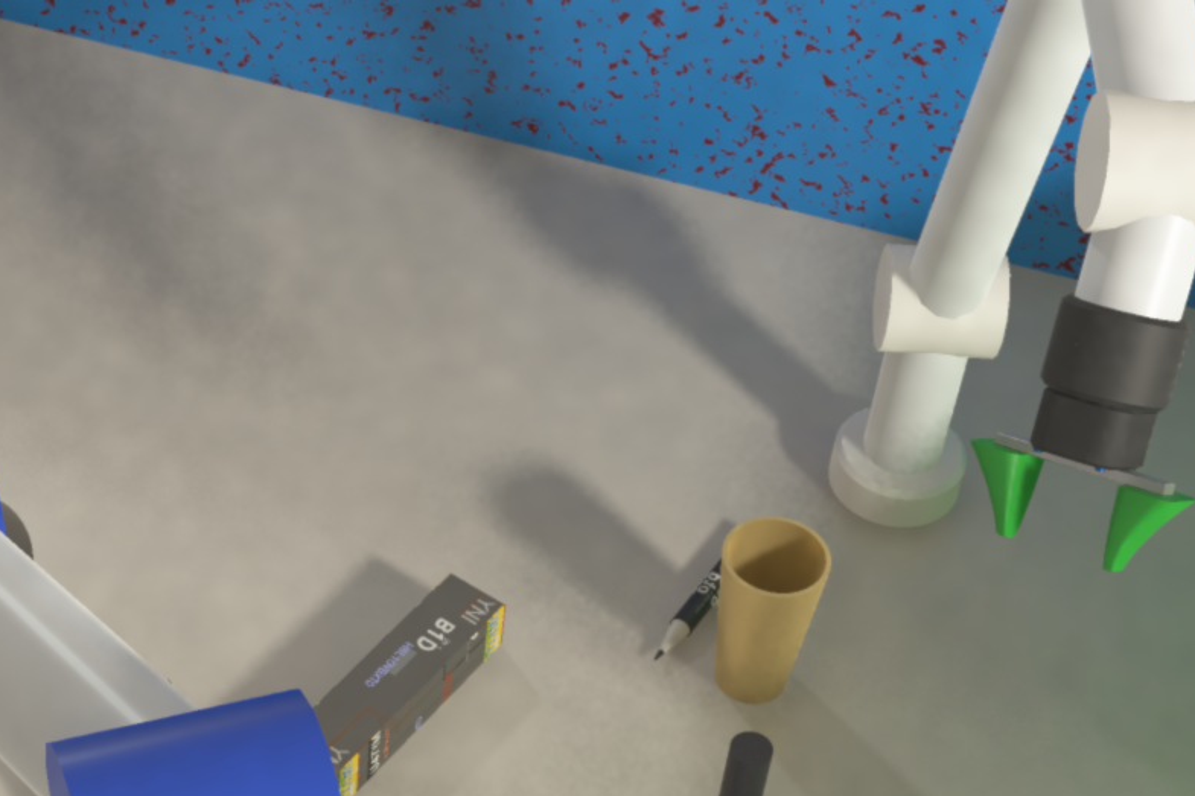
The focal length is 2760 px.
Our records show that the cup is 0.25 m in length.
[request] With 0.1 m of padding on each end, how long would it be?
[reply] 0.45 m
